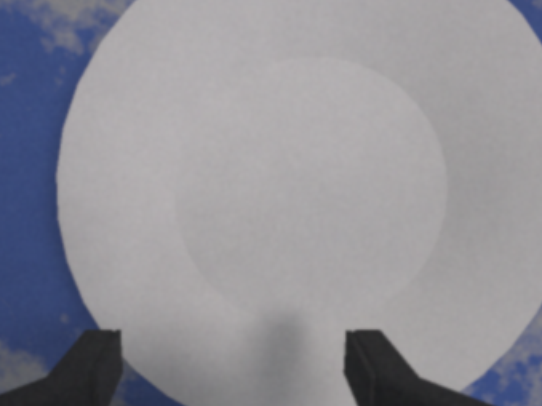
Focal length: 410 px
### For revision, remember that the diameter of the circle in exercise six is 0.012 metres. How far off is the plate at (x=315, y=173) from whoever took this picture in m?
about 0.158 metres

